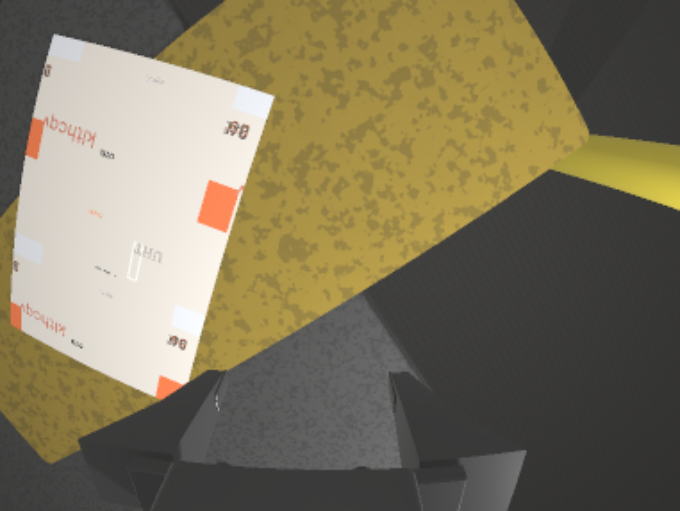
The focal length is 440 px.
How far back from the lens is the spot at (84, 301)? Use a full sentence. Seen from the camera, the spot at (84, 301) lies at a depth of 36 cm.
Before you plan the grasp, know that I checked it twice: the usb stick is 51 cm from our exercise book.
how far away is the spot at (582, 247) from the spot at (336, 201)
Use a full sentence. Going straight from the spot at (336, 201) to the spot at (582, 247) covers 113 cm.
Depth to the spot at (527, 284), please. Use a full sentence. The range from the camera to the spot at (527, 284) is 122 cm.
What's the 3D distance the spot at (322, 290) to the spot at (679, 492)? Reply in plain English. Straight-line distance, the spot at (322, 290) to the spot at (679, 492): 244 cm.
